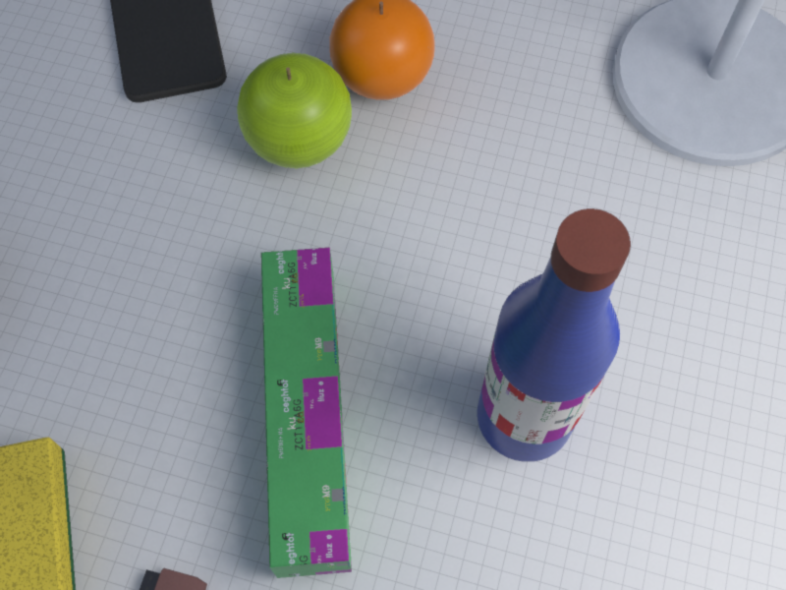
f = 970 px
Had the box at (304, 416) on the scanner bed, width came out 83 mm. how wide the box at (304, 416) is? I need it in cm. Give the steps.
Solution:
True span = 8.3 cm (from the question)
No estimate is needed, so the answer is 8.3 cm.
